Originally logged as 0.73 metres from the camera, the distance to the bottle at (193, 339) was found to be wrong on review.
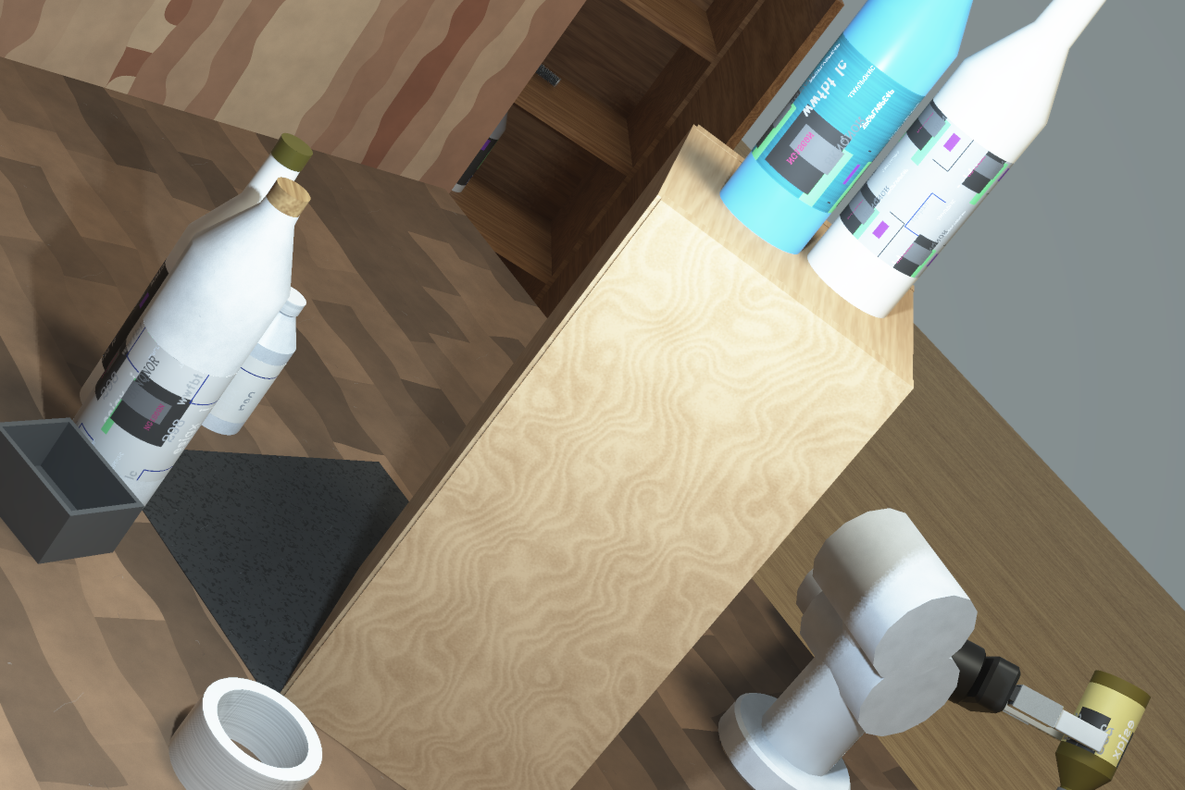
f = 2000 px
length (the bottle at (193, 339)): 0.27 metres.
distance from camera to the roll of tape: 1.49 metres.
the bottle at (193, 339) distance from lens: 1.56 metres.
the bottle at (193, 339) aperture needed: 0.09 metres.
